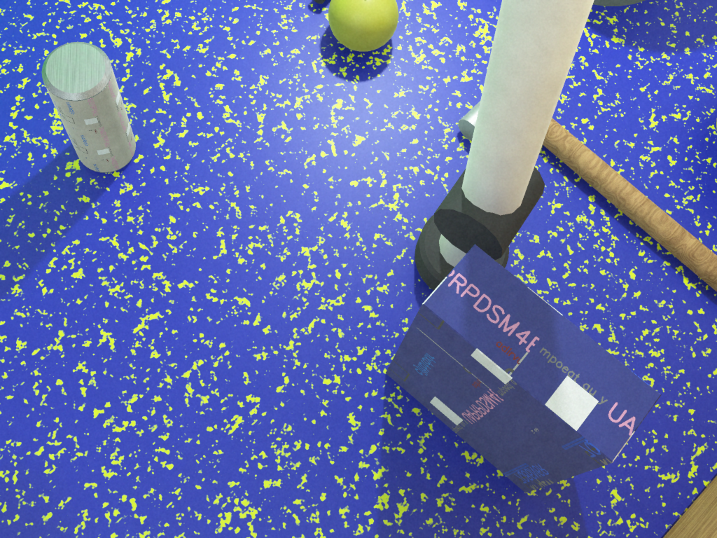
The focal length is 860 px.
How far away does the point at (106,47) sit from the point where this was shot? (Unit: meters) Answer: 0.832 meters
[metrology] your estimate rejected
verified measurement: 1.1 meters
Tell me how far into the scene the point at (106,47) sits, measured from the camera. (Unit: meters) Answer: 1.1 meters
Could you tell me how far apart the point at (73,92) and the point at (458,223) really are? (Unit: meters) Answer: 0.413 meters
